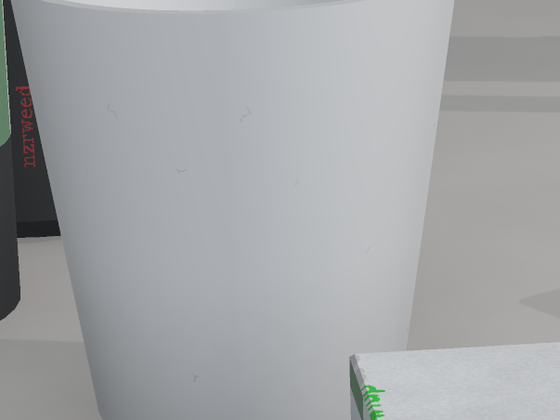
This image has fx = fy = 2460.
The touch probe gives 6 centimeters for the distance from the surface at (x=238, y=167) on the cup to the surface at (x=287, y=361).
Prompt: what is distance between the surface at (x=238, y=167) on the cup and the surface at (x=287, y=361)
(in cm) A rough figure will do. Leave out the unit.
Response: 6

